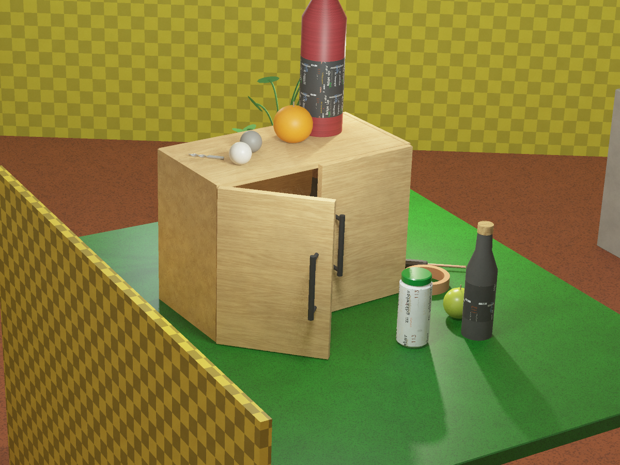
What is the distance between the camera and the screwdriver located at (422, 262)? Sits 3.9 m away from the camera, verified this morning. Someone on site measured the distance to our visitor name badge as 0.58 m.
3.9 m
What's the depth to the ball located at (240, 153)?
3.43 m
